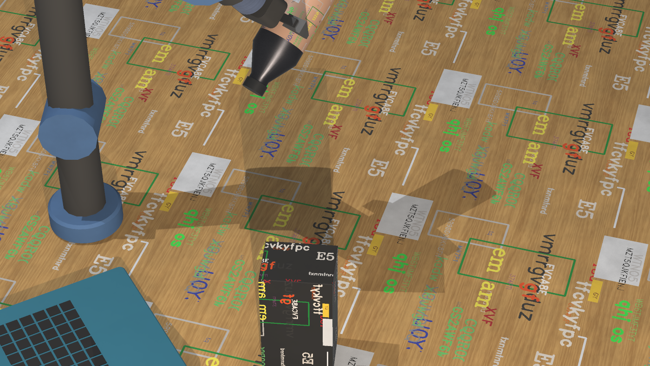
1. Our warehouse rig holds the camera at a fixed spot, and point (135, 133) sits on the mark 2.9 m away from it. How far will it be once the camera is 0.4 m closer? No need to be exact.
2.5 m
